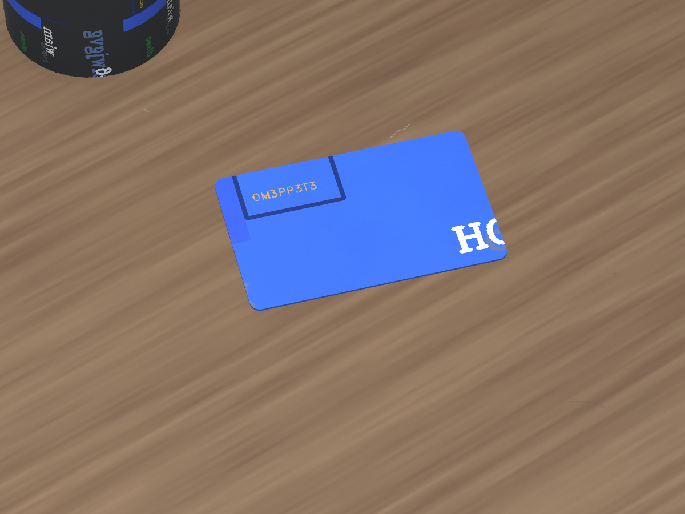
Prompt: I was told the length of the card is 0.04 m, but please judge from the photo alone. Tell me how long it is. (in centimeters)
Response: close to 8.6 centimetres

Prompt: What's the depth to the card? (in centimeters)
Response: Roughly 94.4 centimetres from the viewpoint.

